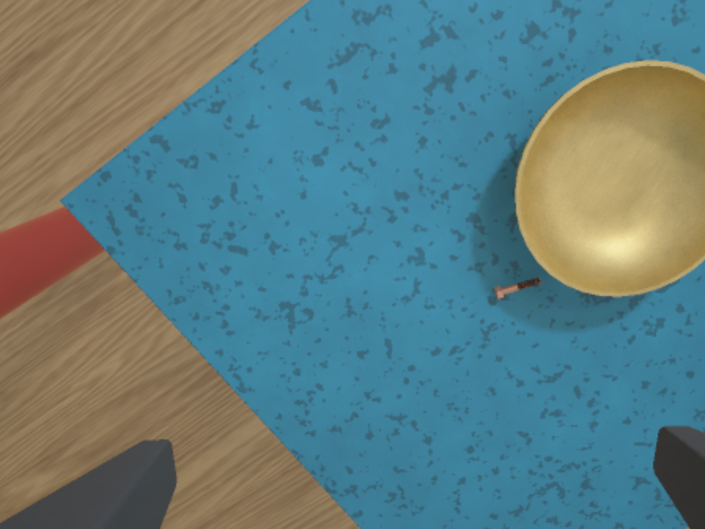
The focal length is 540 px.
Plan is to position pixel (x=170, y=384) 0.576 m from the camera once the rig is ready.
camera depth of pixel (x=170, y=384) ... 1.304 m
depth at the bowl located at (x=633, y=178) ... 0.384 m
